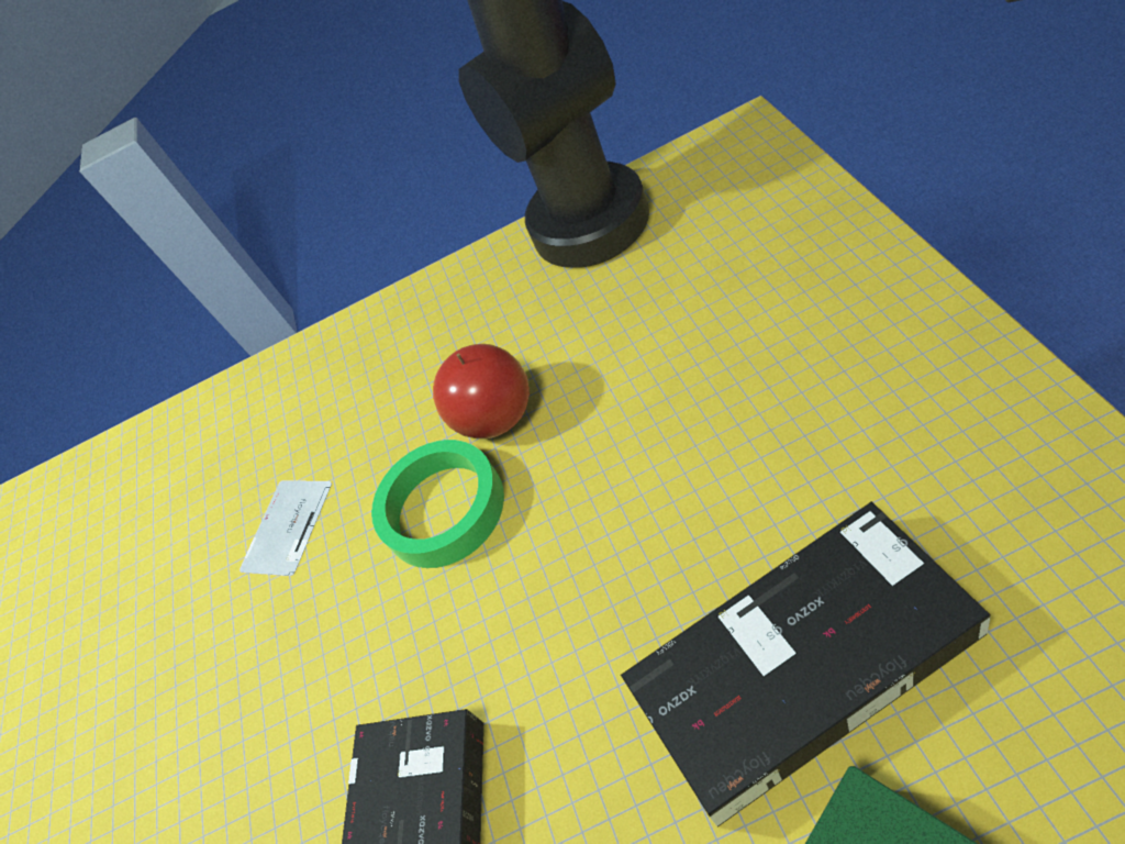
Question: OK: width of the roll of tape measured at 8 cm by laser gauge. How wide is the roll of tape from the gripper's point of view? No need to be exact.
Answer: 8 cm

